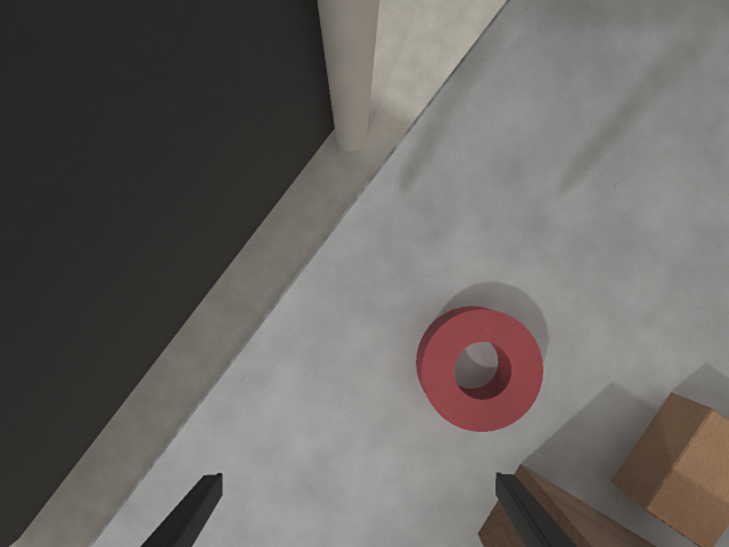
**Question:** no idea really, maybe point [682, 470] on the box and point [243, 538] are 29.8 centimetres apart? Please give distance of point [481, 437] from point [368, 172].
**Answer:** ~94.3 centimetres

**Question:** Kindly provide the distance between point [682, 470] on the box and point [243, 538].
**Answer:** ~24.9 centimetres

